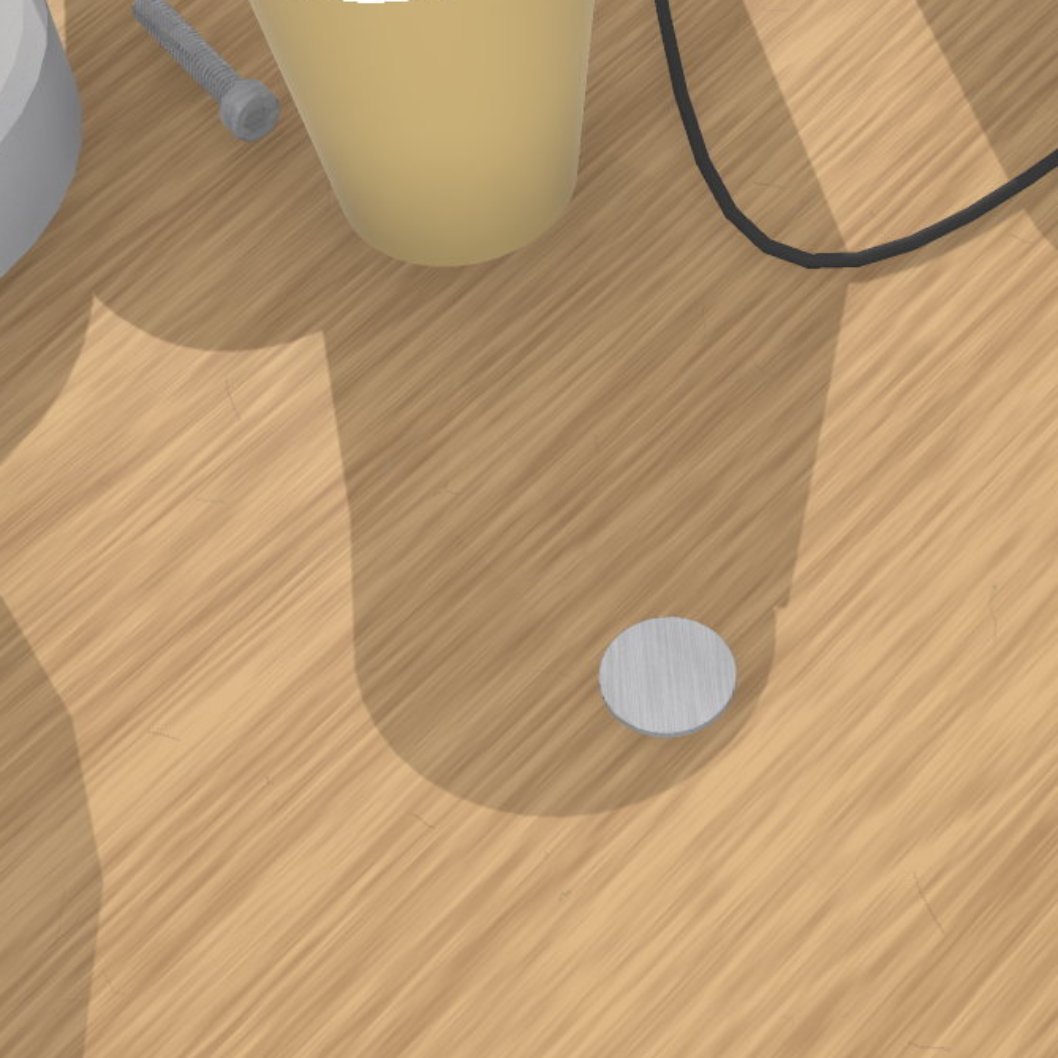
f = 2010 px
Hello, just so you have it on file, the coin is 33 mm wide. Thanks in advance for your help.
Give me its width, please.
33 mm.
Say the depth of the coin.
Roughly 491 mm.
